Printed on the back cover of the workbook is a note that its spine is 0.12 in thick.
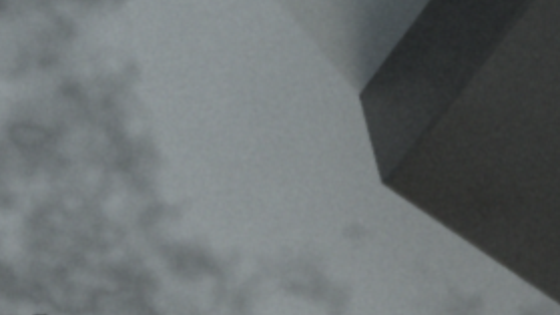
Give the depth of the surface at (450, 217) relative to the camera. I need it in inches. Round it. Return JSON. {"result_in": 5}
